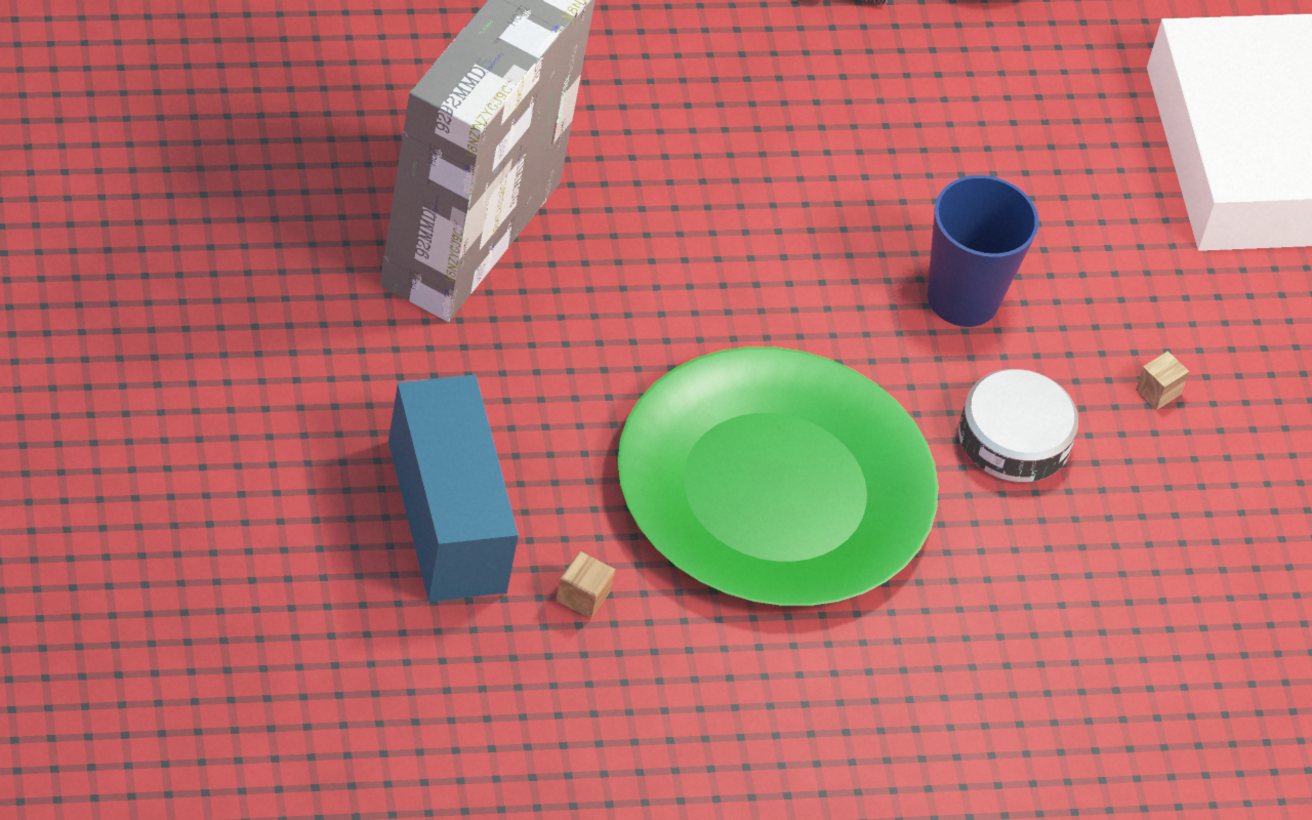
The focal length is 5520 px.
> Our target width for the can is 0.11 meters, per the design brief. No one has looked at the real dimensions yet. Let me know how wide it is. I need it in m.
It's about 0.08 meters across.
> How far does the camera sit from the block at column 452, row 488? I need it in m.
I'd estimate 3.9 meters.
